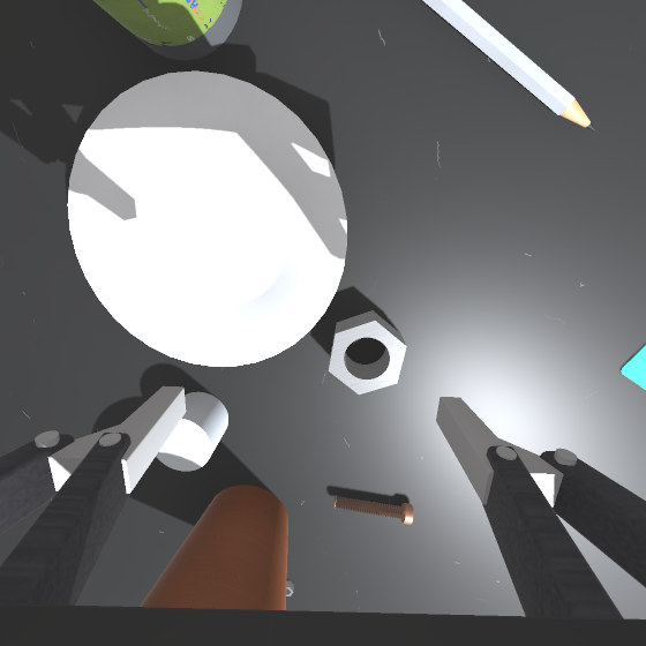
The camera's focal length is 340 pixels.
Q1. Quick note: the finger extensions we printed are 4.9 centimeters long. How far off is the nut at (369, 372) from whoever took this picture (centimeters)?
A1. About 19.8 centimeters.

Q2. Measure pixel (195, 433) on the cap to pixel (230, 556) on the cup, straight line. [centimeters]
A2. ~6.8 centimeters

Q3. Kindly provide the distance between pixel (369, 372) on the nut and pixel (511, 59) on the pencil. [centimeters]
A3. Roughly 16.2 centimeters.

